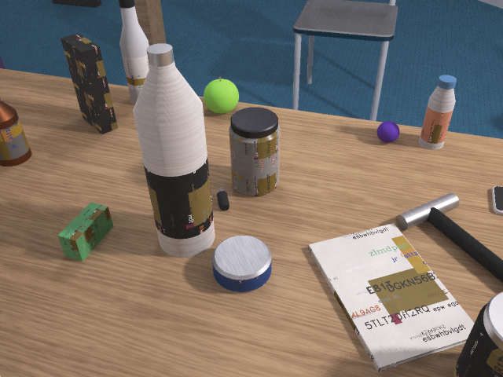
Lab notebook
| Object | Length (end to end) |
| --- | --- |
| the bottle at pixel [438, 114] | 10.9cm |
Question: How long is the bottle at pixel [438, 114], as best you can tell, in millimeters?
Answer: 109 millimeters

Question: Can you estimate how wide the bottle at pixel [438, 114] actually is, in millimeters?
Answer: 34 millimeters

